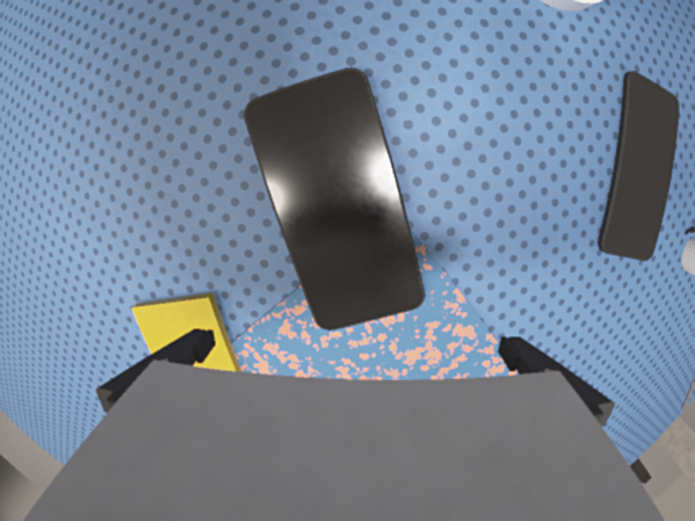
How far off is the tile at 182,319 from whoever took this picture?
22.1 centimeters
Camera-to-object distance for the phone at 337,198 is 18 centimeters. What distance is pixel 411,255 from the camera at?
19 centimeters
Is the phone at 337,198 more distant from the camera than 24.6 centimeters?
no
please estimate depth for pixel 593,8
14.1 centimeters
